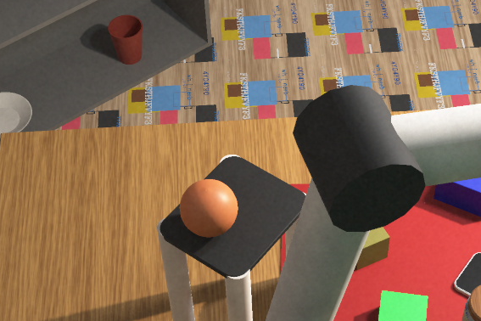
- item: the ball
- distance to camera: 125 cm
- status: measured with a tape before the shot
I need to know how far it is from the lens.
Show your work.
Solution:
Distance ≈ 125.0 cm (your figure)
Answer: 125.0 cm
